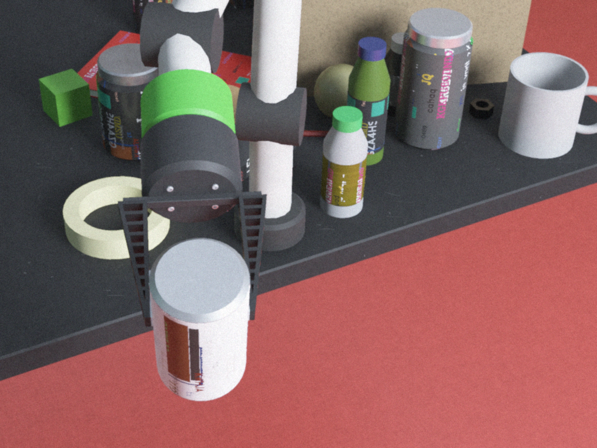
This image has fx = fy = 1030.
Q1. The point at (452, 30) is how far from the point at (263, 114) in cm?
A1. about 28 cm

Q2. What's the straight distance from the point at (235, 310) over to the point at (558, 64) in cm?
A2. about 69.1 cm

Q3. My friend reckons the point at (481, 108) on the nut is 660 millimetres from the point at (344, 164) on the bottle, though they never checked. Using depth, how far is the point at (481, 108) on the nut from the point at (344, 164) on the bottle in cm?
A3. about 27.5 cm

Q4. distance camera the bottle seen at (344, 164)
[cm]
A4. about 105.8 cm

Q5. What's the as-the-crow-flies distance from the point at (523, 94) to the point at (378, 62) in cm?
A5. about 17.8 cm

